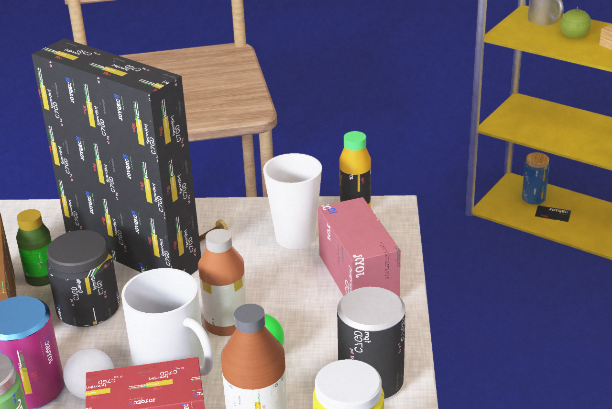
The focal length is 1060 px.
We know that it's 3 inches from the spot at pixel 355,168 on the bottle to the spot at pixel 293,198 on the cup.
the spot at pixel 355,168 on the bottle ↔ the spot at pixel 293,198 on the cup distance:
3 inches.
